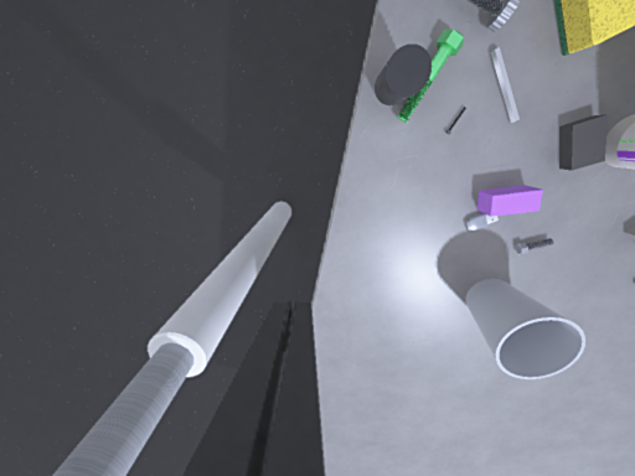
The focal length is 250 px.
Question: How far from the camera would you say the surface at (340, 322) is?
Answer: 35.5 centimetres

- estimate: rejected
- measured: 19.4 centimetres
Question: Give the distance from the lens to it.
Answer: 19.4 centimetres

